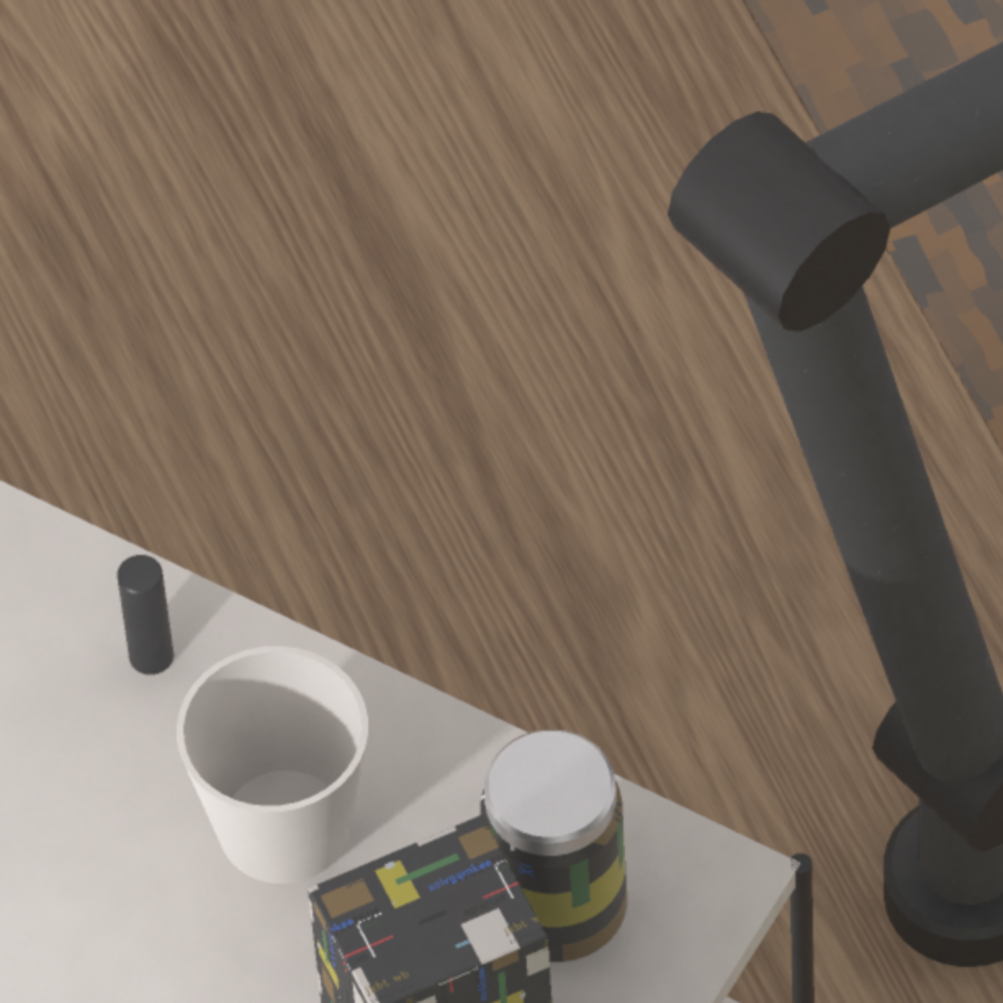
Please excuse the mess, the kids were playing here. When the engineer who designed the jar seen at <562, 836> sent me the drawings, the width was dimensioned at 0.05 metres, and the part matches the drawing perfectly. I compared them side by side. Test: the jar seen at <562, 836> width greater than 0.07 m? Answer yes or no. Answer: No
